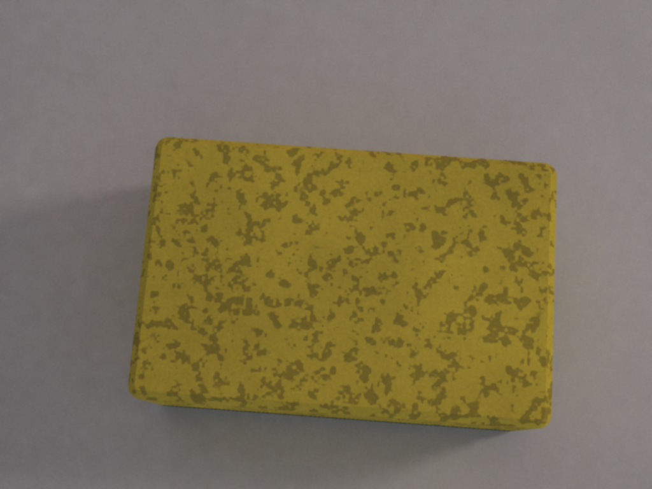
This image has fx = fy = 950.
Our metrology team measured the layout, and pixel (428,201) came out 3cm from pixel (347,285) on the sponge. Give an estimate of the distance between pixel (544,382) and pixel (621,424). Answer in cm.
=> Approx. 5cm.
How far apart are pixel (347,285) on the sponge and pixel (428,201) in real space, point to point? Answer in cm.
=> 3cm.
